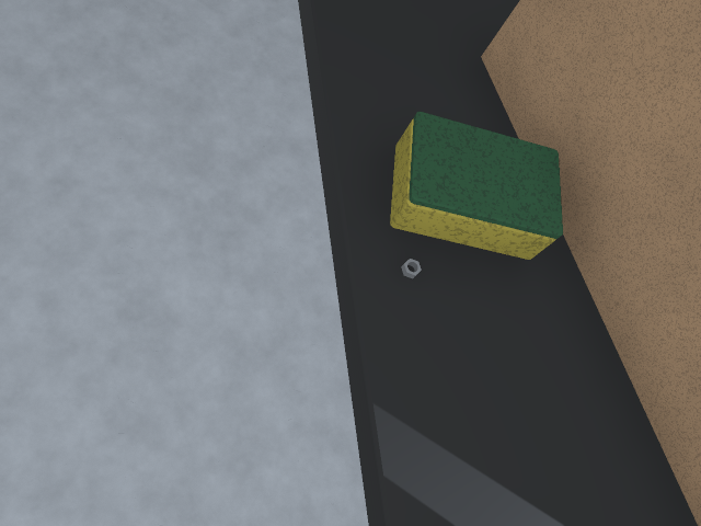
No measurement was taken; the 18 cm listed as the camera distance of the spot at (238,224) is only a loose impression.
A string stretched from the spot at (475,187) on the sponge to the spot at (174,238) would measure 95.1 cm.
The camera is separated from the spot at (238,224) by 130.5 cm.
